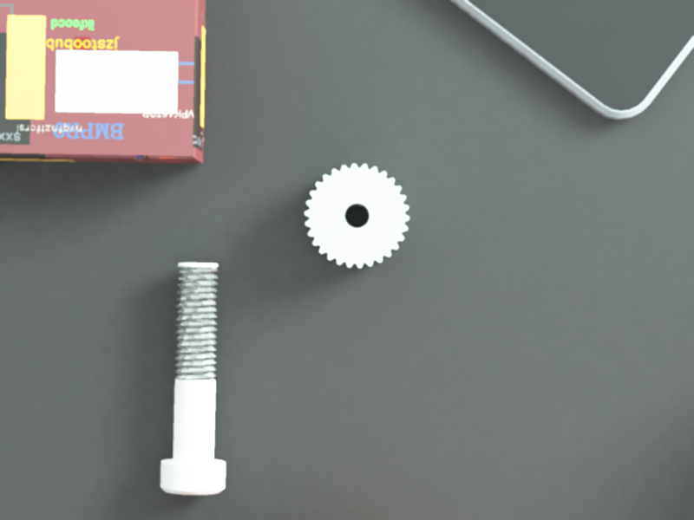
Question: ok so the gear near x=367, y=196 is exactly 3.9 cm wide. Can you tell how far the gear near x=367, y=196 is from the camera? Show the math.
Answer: Physical span = 3.9 cm (given)
Edge pixels: (306, 215), (406, 215)
Span in the image = 406 - 306 = 100 px
Focal length ≈ 1920 px
Distance from the camera = focal length × physical span / span in the image = 1920 × 3.9 / 100 = 74.9 cm
